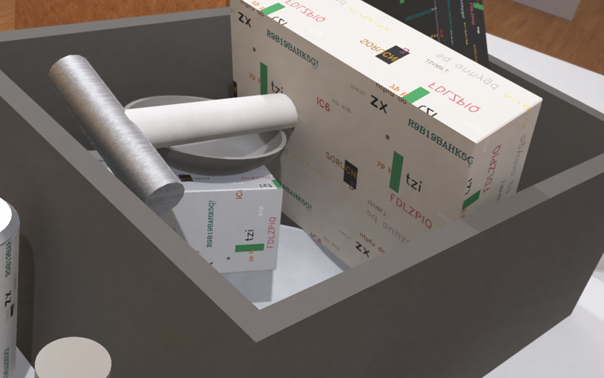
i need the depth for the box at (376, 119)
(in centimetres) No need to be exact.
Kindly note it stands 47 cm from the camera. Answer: 47 cm
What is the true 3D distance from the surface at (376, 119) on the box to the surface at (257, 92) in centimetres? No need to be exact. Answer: 12 cm
